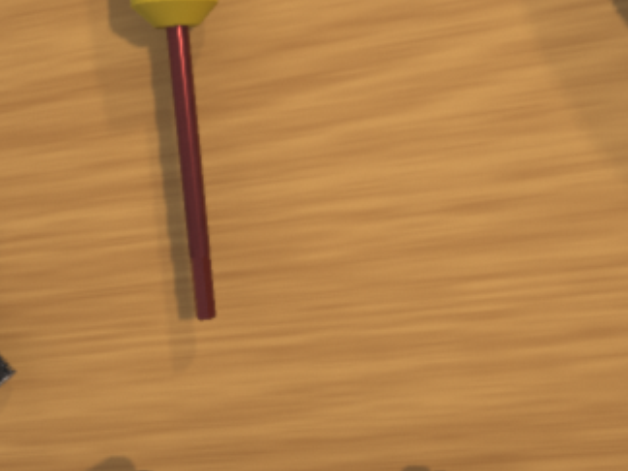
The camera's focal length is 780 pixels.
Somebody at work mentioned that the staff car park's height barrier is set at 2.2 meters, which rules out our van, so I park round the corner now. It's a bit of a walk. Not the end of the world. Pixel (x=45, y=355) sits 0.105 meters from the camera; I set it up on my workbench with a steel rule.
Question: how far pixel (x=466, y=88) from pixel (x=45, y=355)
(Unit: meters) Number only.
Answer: 0.065

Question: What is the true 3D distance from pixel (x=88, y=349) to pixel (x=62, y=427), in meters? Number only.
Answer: 0.012

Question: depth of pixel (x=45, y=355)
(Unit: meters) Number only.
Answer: 0.105

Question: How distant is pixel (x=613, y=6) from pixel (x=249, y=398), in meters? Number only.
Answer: 0.064

